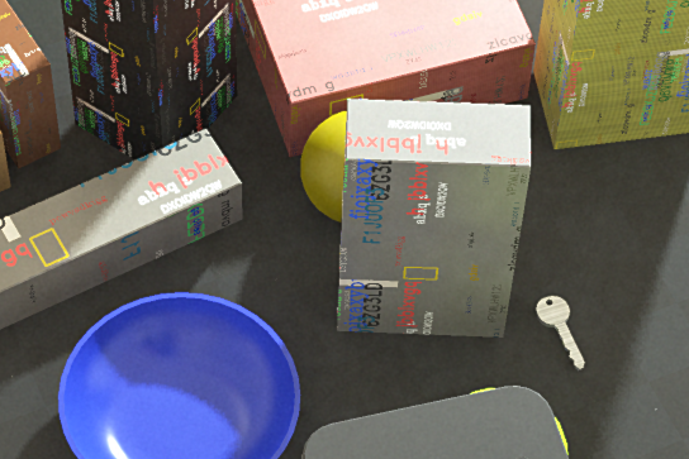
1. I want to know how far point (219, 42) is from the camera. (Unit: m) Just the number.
1.38
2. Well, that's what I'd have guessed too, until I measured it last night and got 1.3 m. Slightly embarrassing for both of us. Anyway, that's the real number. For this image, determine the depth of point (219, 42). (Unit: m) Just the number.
1.3
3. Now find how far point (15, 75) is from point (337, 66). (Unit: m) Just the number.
0.18
